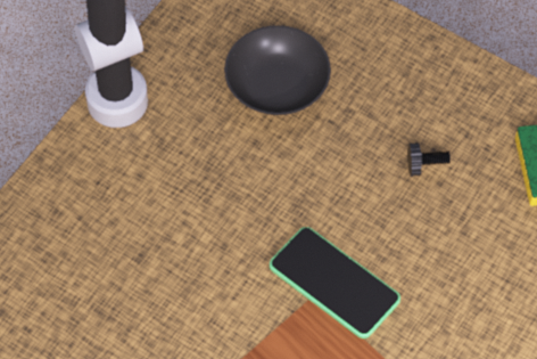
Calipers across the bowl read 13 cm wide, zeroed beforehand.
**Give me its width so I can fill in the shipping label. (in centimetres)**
13 cm.

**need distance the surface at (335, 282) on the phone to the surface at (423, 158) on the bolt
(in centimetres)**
About 19 cm.

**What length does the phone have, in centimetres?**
About 15 cm.

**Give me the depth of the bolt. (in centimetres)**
About 192 cm.

